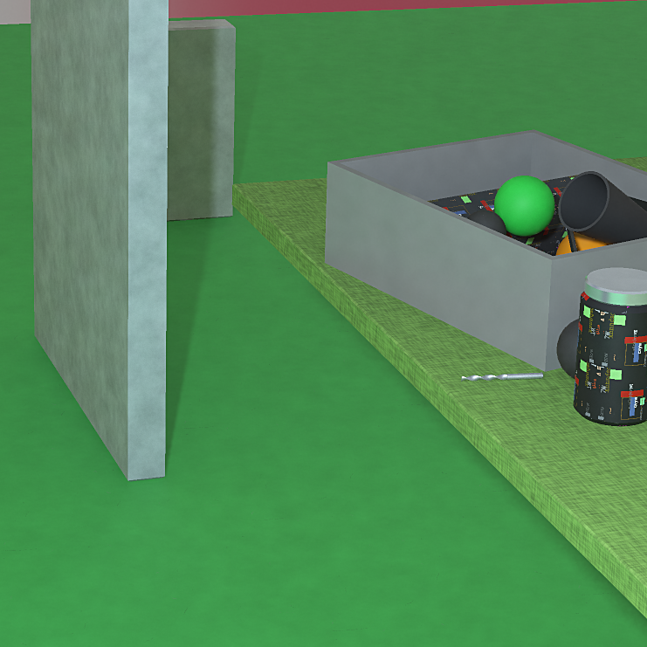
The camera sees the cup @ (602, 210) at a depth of 2.56m.
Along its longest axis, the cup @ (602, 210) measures 0.09m.
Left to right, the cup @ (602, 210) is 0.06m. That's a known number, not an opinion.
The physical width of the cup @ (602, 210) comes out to 0.06m.
